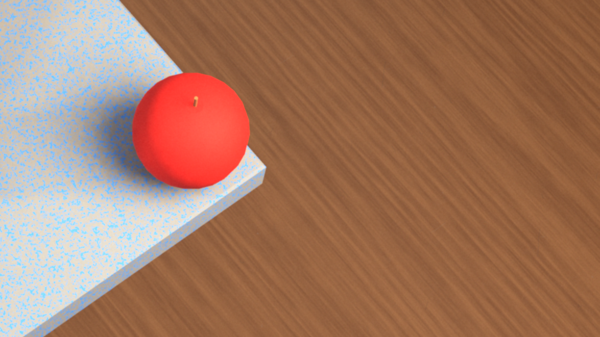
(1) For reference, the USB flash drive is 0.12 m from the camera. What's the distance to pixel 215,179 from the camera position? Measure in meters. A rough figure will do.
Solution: Roughly 1.2 m.
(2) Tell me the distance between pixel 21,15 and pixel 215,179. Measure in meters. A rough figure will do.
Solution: Roughly 0.2 m.
